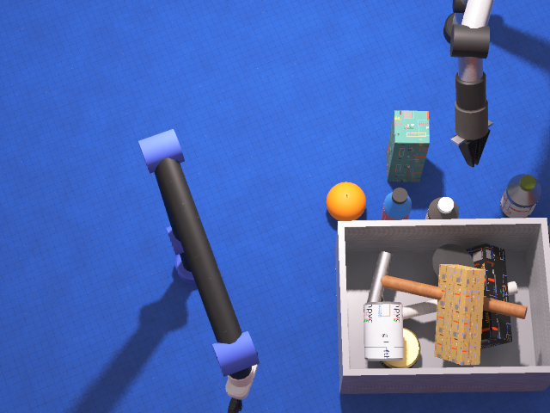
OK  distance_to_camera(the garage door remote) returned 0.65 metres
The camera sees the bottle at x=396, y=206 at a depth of 2.3 metres.
